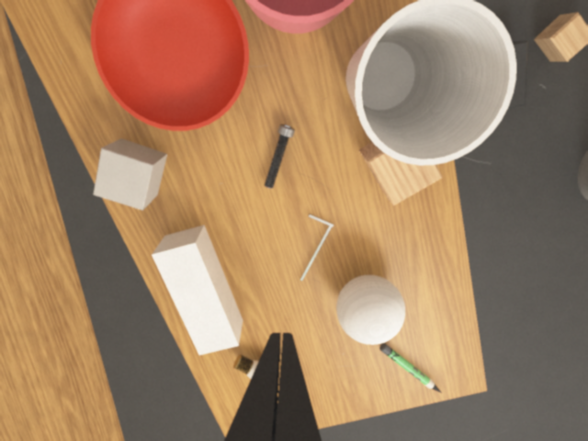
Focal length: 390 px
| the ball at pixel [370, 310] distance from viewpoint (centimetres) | 29.8 |
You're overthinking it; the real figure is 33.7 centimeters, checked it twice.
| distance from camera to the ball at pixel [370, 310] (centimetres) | 33.7 |
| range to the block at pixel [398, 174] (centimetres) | 30.5 |
